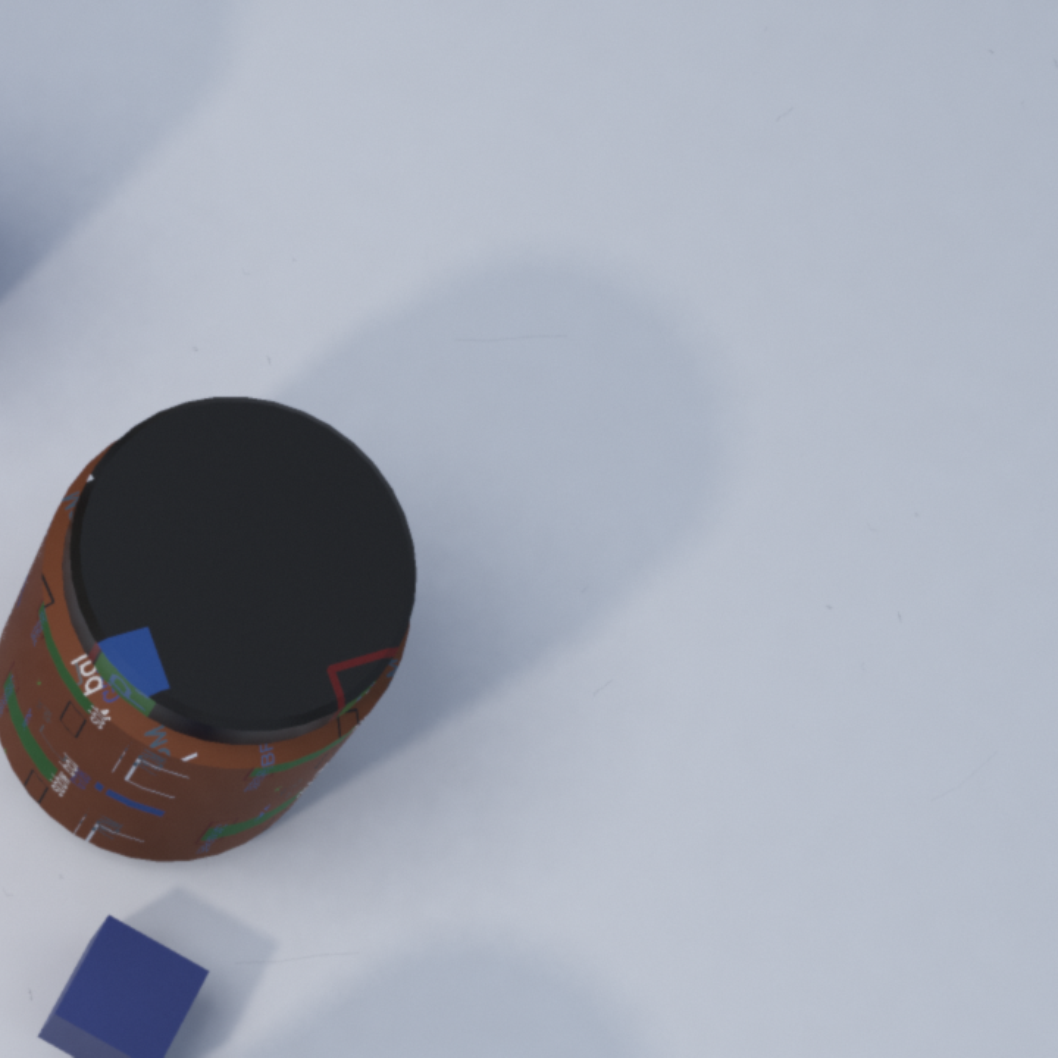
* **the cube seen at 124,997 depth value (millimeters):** 790
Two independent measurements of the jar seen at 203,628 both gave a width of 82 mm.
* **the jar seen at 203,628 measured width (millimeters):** 82
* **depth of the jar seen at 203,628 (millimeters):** 736
